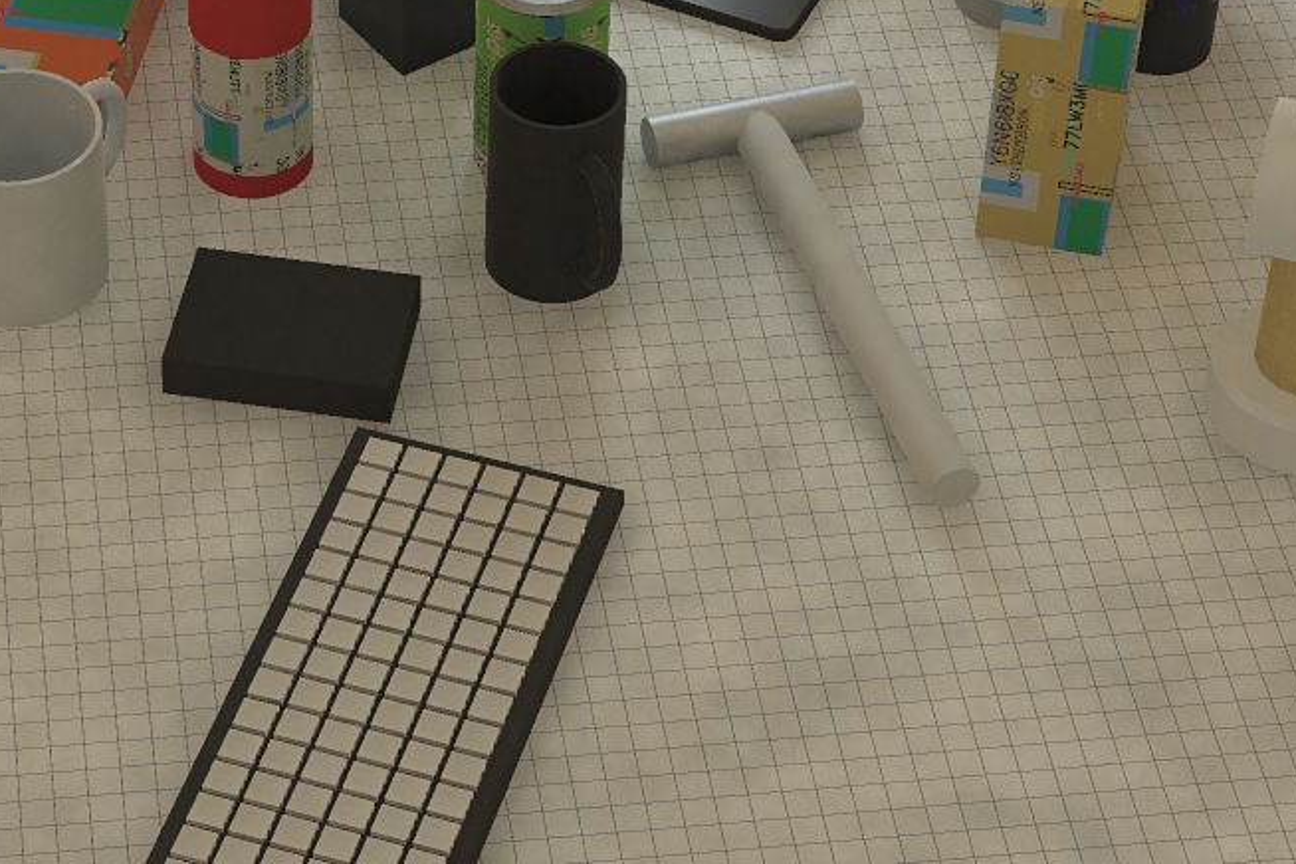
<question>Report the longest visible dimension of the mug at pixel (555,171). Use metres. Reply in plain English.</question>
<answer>The span of the mug at pixel (555,171) along its longest direction is 0.13 m.</answer>
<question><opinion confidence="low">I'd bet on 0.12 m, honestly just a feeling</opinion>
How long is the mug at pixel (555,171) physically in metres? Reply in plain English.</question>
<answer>The longest visible dimension of the mug at pixel (555,171) is 0.13 m.</answer>
